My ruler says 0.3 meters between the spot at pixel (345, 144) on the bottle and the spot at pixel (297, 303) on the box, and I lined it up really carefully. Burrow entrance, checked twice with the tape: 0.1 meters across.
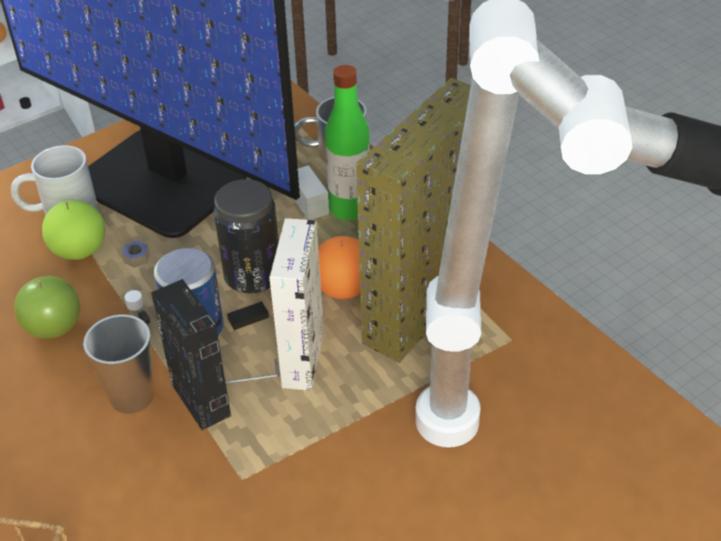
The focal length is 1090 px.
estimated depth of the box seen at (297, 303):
1.2 meters
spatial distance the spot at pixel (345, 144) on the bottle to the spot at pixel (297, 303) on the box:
0.3 meters
